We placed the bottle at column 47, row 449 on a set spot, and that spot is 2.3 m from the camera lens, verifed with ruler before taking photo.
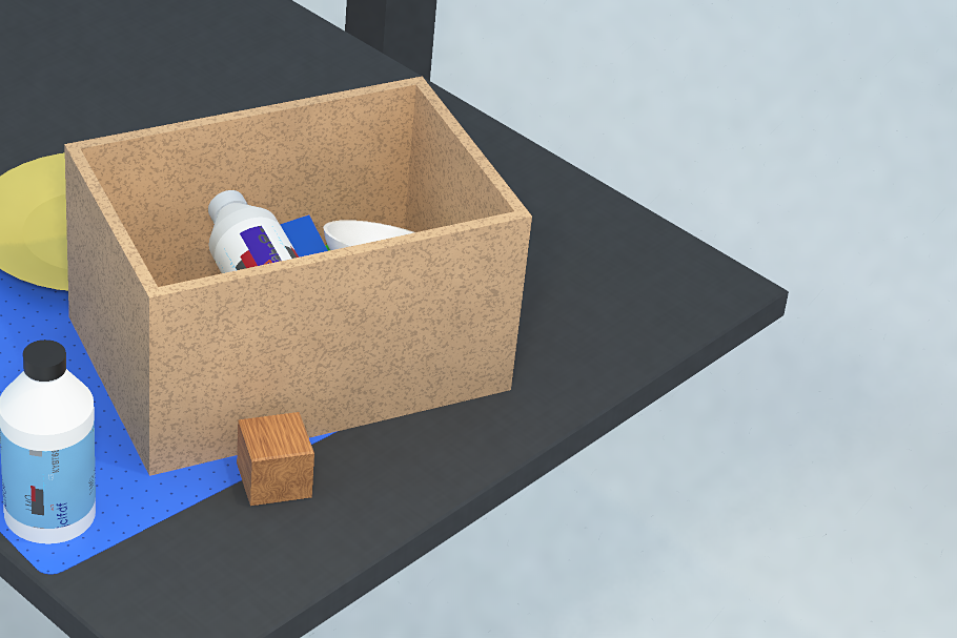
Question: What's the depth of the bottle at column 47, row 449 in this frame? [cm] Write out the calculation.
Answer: Distance = 230.0 cm (given)
Answer: 230.0 cm
